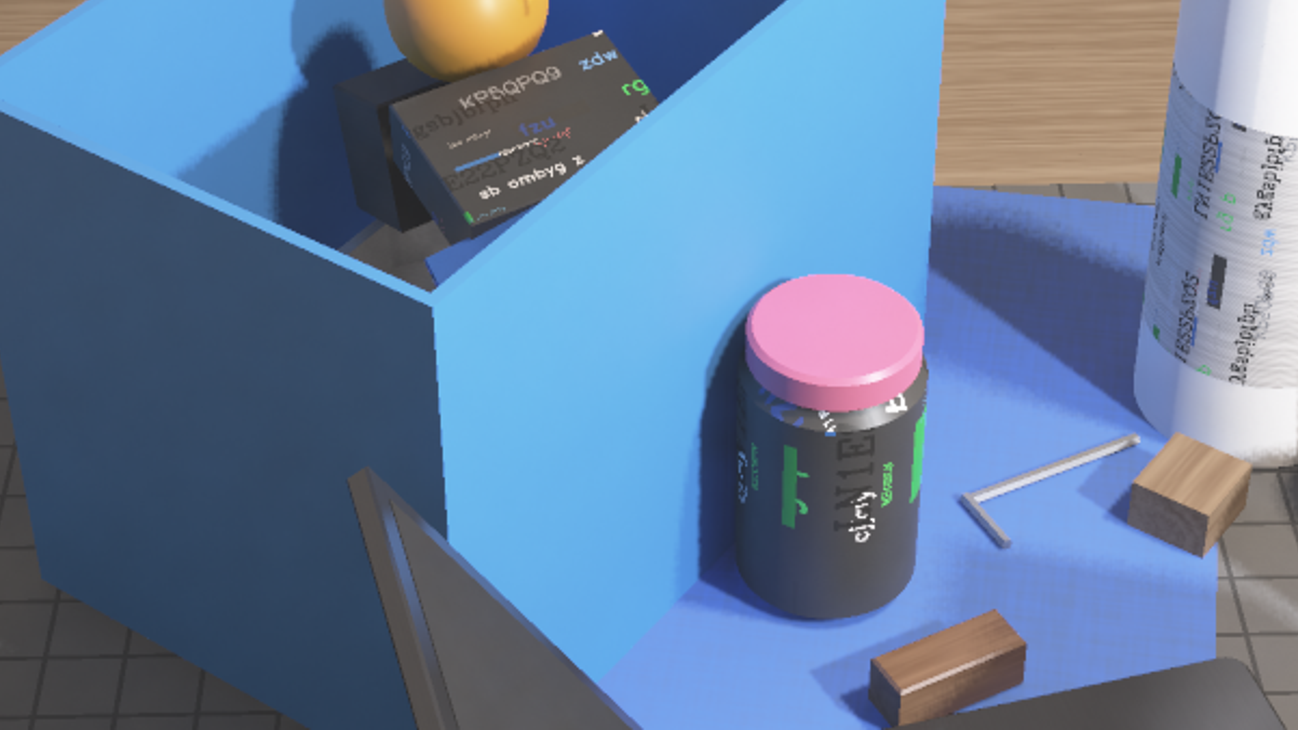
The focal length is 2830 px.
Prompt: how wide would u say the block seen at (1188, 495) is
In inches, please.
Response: 1.5 inches.

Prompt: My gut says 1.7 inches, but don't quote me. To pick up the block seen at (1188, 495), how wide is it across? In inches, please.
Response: 1.5 inches.

